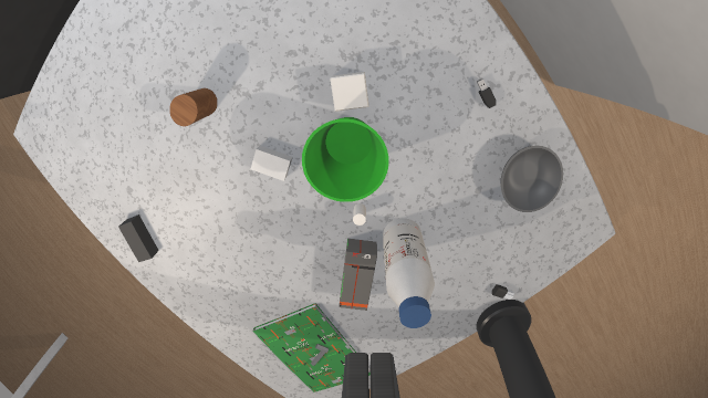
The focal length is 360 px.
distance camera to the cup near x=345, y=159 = 16.9 in.
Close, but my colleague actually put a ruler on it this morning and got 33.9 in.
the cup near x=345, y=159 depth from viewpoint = 33.9 in.
